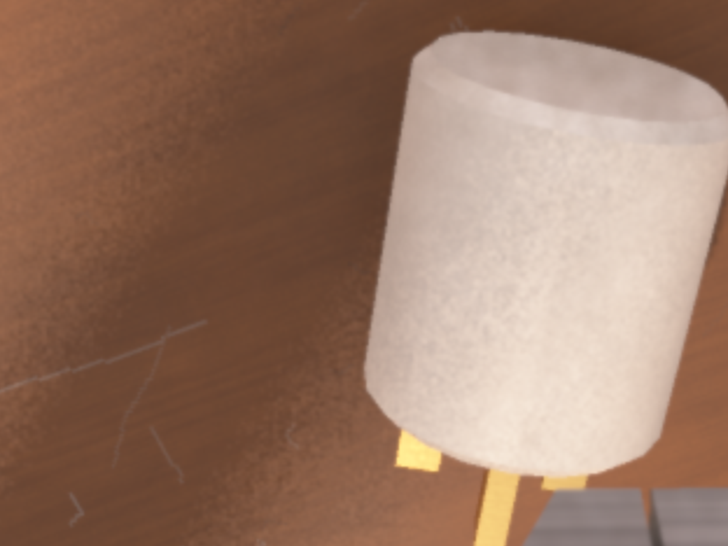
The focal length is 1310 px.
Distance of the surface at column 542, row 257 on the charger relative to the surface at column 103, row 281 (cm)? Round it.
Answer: Approx. 8 centimetres
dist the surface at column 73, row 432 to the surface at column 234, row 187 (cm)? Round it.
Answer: Approx. 5 centimetres
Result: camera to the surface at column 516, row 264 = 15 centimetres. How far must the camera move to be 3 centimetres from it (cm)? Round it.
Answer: 12 centimetres
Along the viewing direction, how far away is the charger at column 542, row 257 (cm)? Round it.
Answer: Approx. 15 centimetres
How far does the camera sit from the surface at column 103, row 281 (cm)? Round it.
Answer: Approx. 20 centimetres
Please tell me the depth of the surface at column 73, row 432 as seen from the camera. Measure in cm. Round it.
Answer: Approx. 21 centimetres
